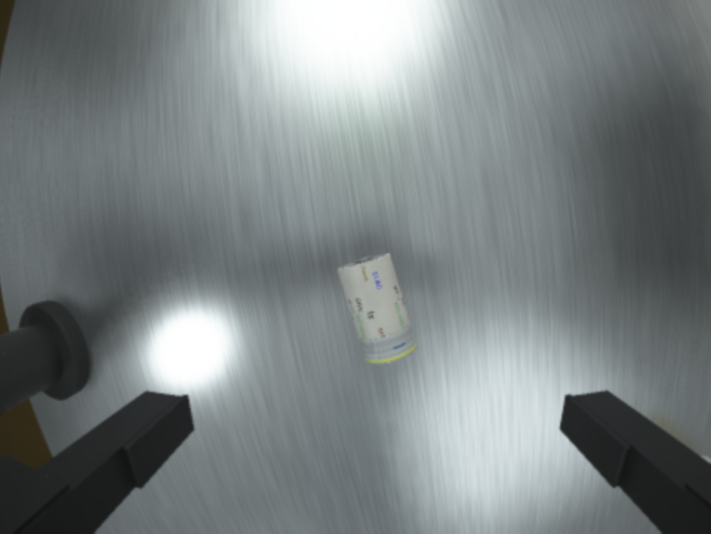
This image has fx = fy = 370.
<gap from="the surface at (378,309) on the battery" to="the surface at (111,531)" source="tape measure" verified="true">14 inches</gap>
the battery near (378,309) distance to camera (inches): 7.1
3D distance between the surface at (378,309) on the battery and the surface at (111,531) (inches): 14
